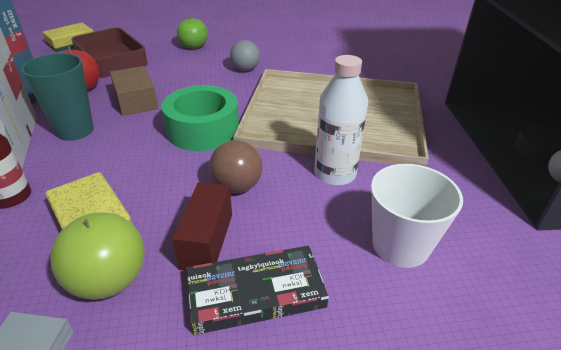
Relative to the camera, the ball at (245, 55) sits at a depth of 77.6 cm.
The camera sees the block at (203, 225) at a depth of 43.2 cm.
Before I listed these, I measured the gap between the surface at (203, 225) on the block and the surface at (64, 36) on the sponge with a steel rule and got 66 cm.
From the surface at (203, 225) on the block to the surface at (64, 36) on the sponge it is 66 cm.
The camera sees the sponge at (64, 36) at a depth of 86.7 cm.
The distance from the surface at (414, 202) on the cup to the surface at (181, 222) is 25.5 cm.
